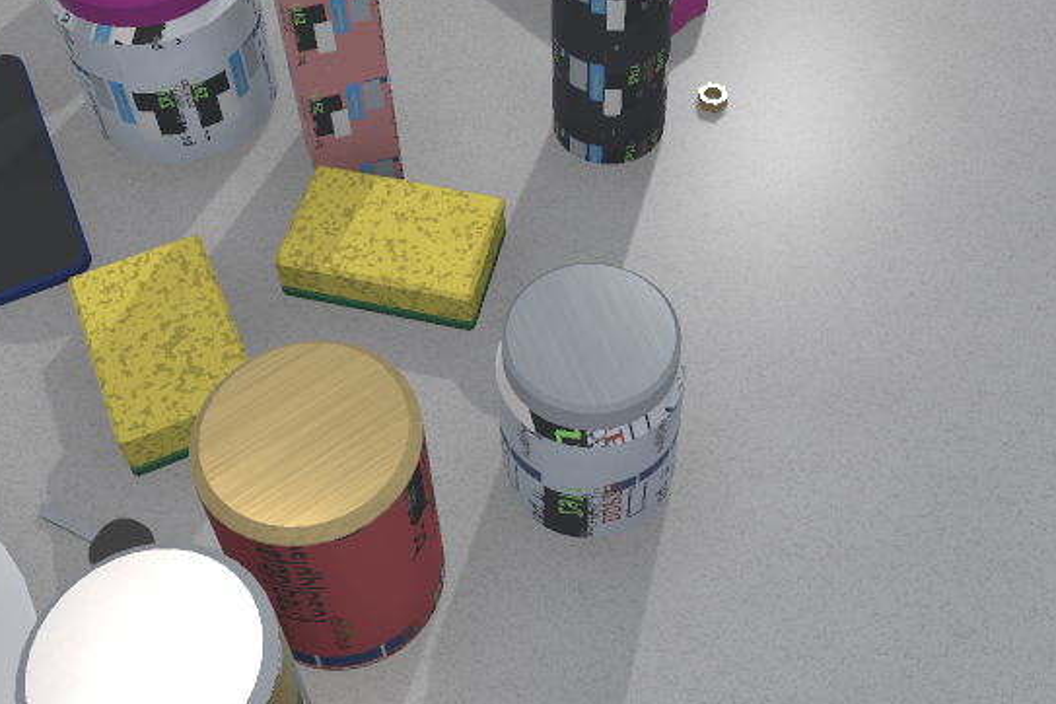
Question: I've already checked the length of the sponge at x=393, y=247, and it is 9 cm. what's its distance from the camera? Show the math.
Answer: Actual span = 9.0 cm (from the question)
Edge pixels: (291, 226), (495, 266)
Span in pixels = sqrt((495 - 291)**2 + (266 - 226)**2) = 208 px
Focal length ~ 1390 px
Depth = focal length * actual span / span in pixels = 1390 * 9.0 / 208 = 60.1 cm
